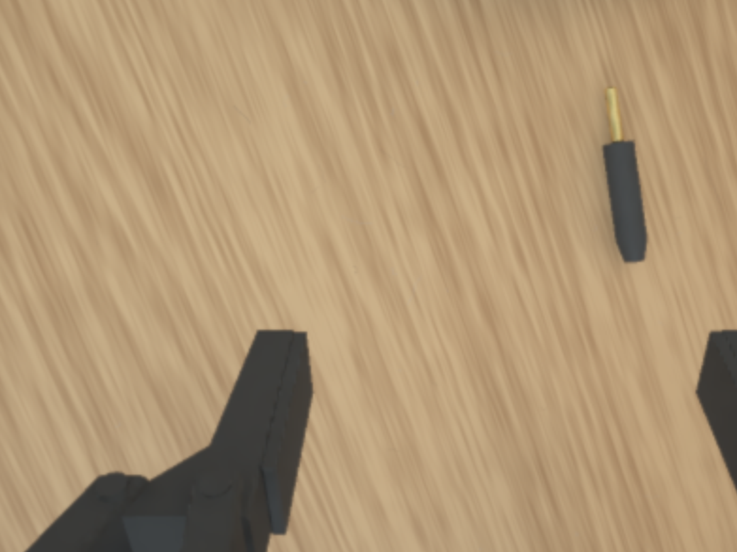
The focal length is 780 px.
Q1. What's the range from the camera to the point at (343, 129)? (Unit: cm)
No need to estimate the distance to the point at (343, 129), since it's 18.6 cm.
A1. 18.6 cm

